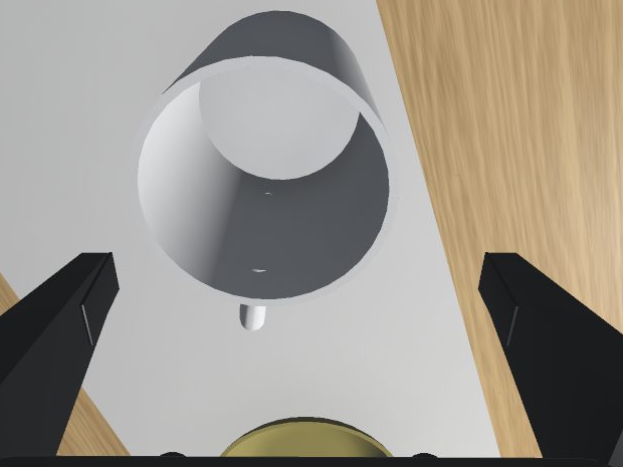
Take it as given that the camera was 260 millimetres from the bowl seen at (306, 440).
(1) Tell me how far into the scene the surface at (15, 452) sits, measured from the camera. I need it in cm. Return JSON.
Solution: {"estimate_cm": 6.3}
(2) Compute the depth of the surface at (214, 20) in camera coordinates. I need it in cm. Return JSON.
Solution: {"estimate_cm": 17.5}
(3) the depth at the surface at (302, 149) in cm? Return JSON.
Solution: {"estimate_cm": 19.2}
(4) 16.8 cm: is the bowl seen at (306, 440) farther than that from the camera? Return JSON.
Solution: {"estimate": true}
